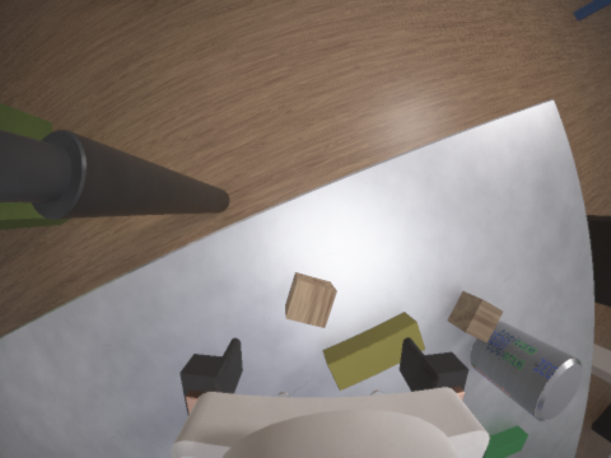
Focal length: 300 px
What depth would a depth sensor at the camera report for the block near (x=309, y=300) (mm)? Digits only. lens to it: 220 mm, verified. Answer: 220
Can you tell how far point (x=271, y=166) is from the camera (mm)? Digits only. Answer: 1026
